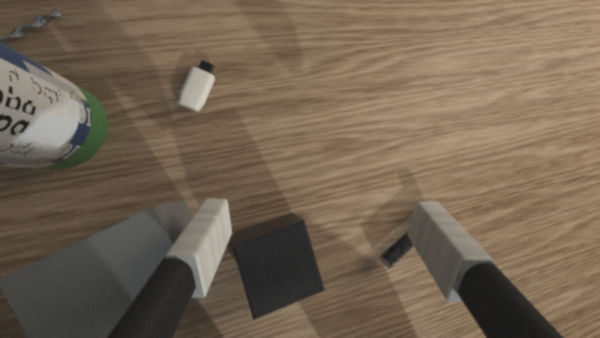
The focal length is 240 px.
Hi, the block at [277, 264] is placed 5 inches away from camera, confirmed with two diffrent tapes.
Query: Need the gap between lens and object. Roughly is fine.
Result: 5 inches, going by the figure you gave.
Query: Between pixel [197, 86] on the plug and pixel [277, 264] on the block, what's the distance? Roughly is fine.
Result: 5 inches
